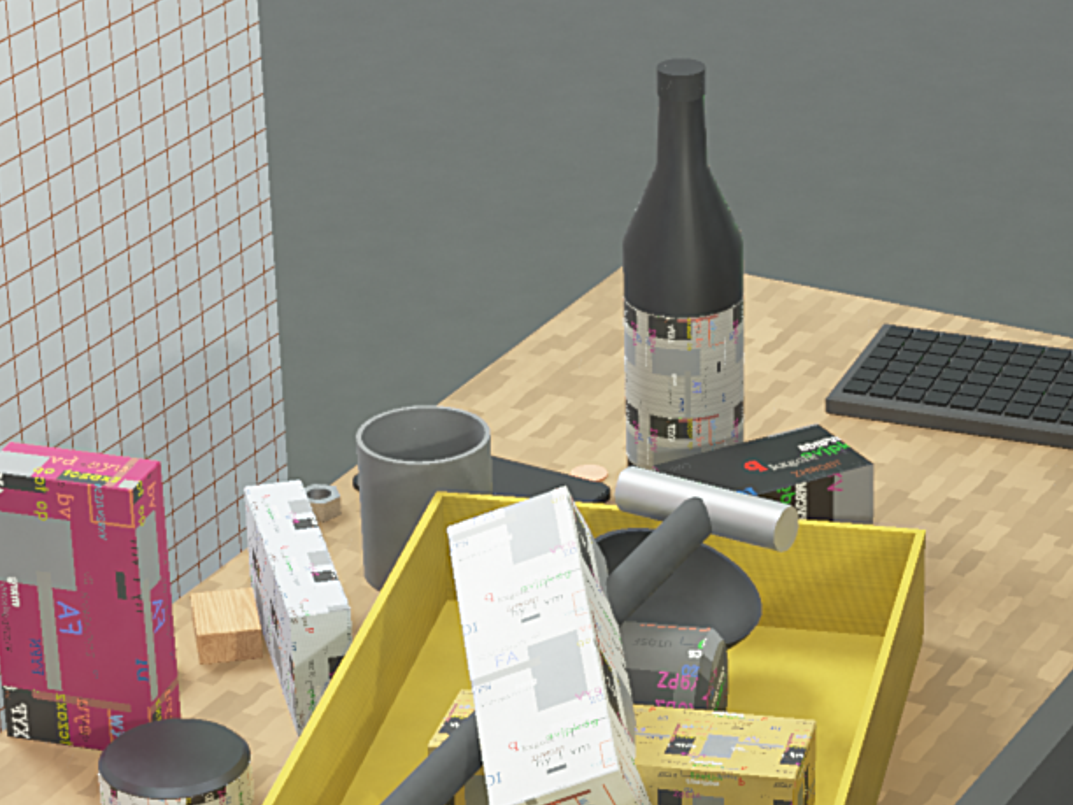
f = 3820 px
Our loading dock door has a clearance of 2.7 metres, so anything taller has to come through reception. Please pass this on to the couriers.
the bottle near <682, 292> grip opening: 0.07 metres
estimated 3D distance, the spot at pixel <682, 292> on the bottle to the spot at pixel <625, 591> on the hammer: 0.29 metres
